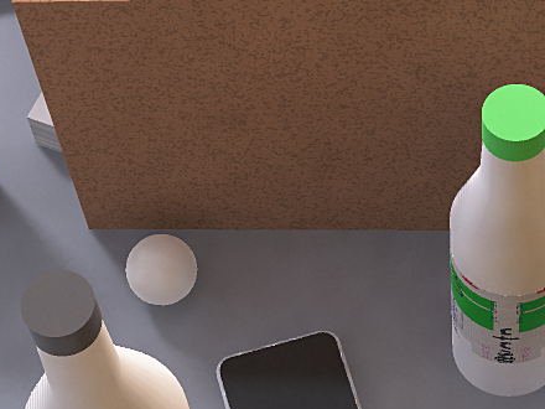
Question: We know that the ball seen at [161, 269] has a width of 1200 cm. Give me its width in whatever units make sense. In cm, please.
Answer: I think there's been a mix-up: it looks like 3.8 cm, not 1200 cm.

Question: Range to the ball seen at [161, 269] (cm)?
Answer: 108.9 cm

